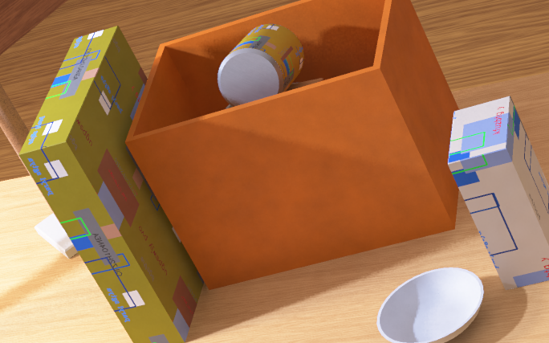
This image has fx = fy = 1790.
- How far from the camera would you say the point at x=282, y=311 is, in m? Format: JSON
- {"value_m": 1.97}
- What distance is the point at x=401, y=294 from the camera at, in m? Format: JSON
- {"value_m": 1.87}
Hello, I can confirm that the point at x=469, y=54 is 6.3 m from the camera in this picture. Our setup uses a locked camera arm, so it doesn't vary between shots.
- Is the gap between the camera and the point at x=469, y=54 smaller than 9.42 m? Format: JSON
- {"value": true}
